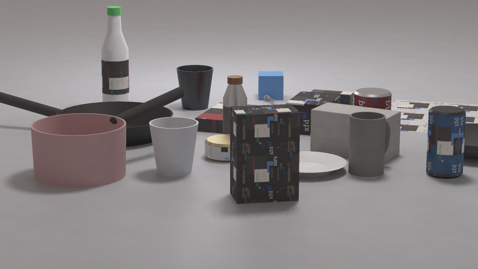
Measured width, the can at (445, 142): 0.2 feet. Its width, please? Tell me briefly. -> Measured across, the can at (445, 142) comes to 0.2 feet.
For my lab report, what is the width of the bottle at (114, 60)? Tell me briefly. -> The bottle at (114, 60) measures 0.2 feet across.
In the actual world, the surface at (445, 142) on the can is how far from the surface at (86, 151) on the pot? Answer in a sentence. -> From the surface at (445, 142) on the can to the surface at (86, 151) on the pot it is 2 feet.
